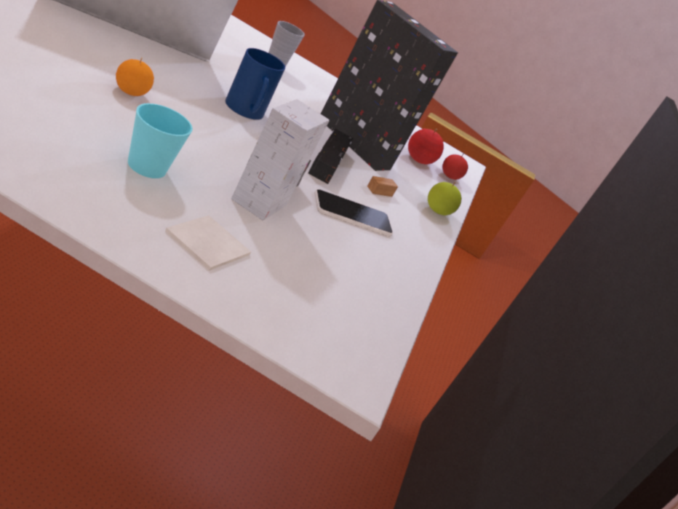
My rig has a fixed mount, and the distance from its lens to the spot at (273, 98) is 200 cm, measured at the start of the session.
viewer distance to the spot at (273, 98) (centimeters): 200
